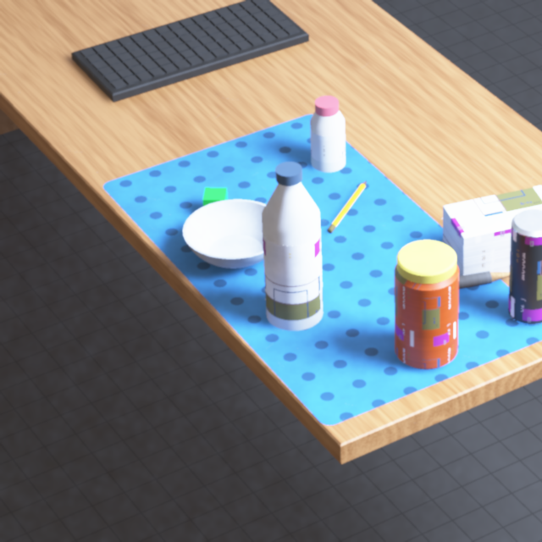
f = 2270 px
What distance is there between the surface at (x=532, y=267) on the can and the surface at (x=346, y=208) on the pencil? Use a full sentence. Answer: The vector from the surface at (x=532, y=267) on the can to the surface at (x=346, y=208) on the pencil has a length of 0.3 m.
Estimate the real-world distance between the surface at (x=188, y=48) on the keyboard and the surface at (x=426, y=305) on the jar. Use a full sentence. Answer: The vector from the surface at (x=188, y=48) on the keyboard to the surface at (x=426, y=305) on the jar has a length of 0.8 m.
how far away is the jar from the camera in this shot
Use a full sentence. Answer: The distance from the camera to the jar is 2.5 m.
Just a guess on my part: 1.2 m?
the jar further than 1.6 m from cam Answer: Yes.
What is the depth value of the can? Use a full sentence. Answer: Measured from the camera, the can is 2.6 m away.
